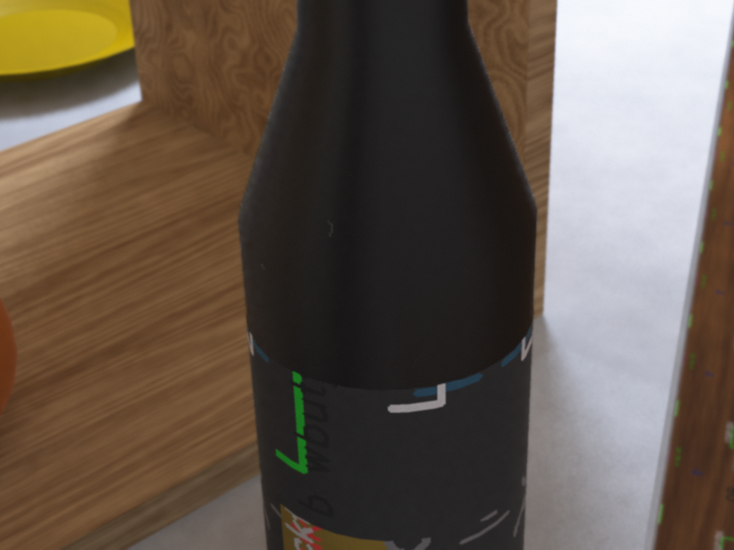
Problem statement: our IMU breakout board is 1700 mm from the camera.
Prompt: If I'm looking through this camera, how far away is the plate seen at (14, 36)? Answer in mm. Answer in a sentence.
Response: Relative to the camera, the plate seen at (14, 36) sits at a depth of 726 mm.

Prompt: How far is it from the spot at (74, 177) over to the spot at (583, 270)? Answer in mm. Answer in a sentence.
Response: The vector from the spot at (74, 177) to the spot at (583, 270) has a length of 211 mm.

